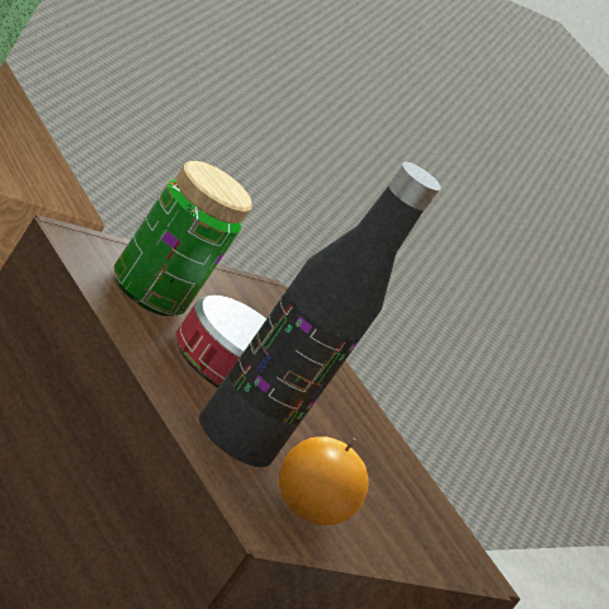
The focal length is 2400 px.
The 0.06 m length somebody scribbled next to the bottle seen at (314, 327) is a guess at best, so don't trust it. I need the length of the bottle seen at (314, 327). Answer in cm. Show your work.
Distance from the camera ≈ 160.4 cm
Edges: (225, 452), (425, 171)
Span in the image = √((425 - 225)² + (452 - 171)²) = 345 px
Real span = distance from the camera × span in the image / focal length = 160.4 × 345 / 2400 = 23.1 cm
